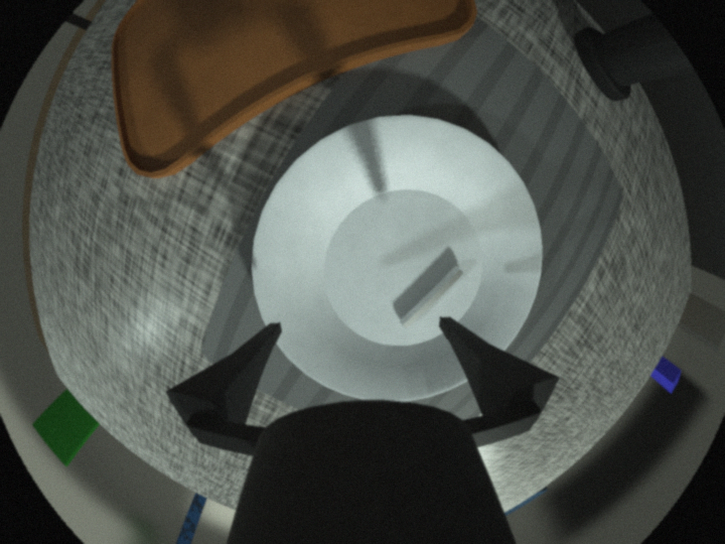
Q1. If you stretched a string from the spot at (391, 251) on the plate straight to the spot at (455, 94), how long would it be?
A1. 11.9 cm

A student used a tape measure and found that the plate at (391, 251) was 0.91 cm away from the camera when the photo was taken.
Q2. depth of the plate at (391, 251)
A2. That 0.91 cm doesn't fit this picture. I'd estimate 15 cm.

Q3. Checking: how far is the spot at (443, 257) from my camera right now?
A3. 15.2 cm

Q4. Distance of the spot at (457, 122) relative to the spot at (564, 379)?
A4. 31 cm

